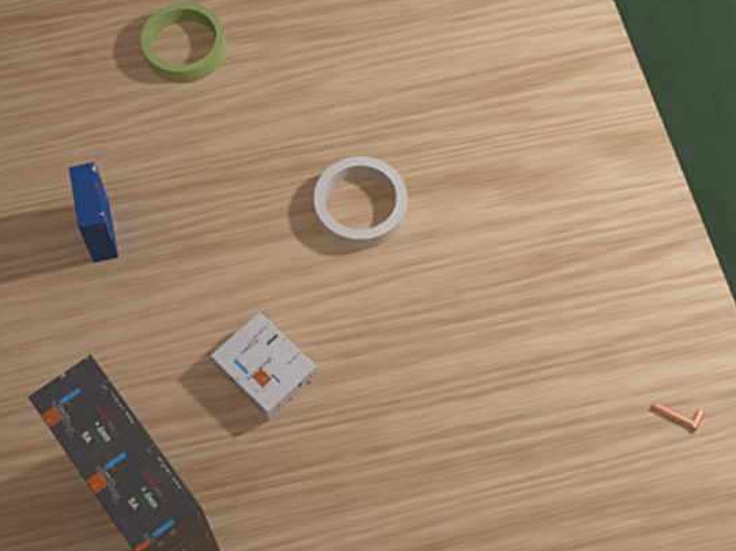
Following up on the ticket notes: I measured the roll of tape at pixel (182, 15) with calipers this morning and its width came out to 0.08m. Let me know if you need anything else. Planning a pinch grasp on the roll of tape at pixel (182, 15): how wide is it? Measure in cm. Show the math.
True size = 8.0 cm (as stated)
Answer: 8.0 cm
